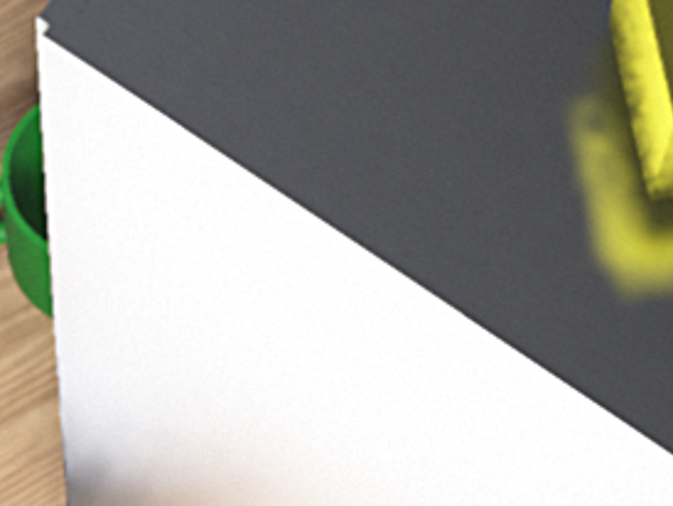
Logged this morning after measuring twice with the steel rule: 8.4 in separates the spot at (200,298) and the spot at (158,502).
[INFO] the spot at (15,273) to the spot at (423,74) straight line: 24.5 in
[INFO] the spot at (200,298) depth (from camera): 46 in
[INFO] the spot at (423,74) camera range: 42.3 in
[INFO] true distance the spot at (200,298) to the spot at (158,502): 8.4 in
